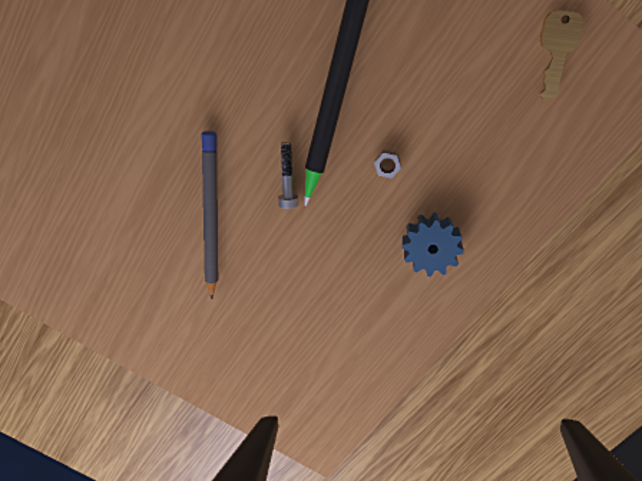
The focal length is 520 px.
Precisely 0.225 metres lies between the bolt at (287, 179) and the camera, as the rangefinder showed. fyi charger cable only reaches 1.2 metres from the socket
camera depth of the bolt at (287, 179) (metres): 0.225
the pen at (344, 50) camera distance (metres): 0.2
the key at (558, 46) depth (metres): 0.193
